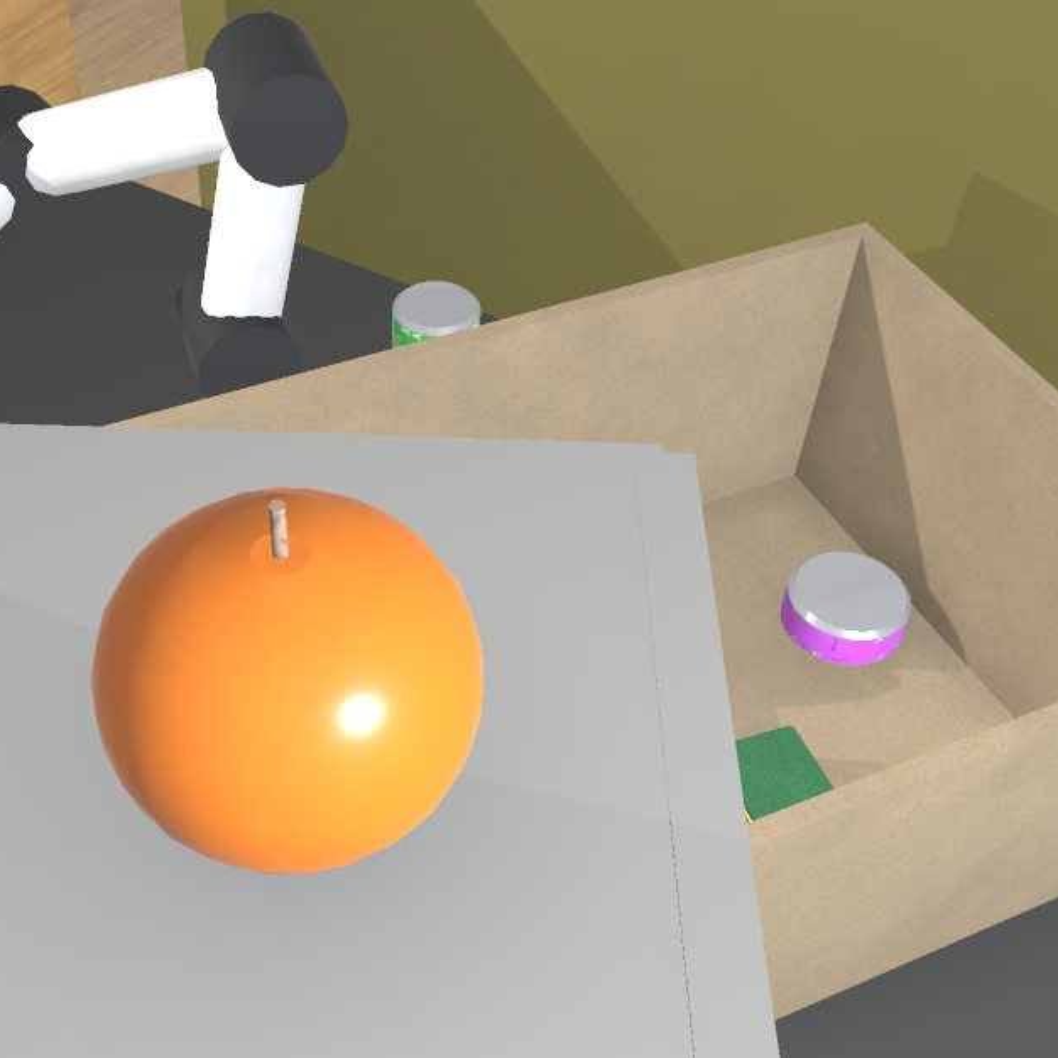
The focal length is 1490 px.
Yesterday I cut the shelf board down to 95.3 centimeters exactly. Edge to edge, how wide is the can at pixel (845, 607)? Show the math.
Distance ≈ 102.9 cm
Edges: (786, 588), (903, 627)
Size in the image = √((903 - 786)² + (627 - 588)²) = 123 px
Physical size = distance · size in the image / focal length = 102.9 · 123 / 1490 = 8.5 cm
